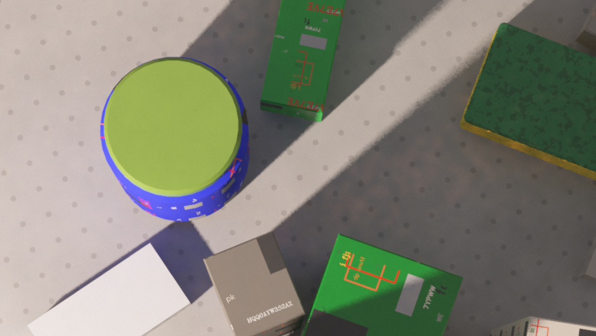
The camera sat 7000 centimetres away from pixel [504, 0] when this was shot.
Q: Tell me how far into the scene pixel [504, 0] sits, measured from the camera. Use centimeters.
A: About 135.1 centimetres, going by the photo. Is 7000 centimetres a typo?
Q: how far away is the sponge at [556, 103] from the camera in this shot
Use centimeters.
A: 130.8 centimetres
